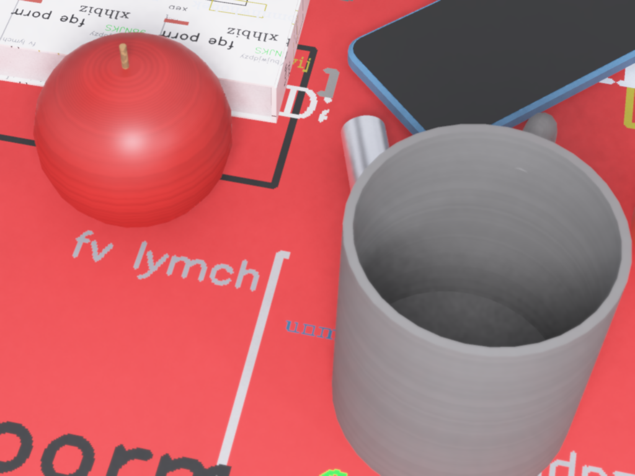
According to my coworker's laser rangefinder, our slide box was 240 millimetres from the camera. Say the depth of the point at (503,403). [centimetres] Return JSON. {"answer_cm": 37.9}
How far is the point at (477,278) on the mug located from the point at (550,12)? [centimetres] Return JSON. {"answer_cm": 15.5}
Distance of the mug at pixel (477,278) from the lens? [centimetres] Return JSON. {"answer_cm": 47}
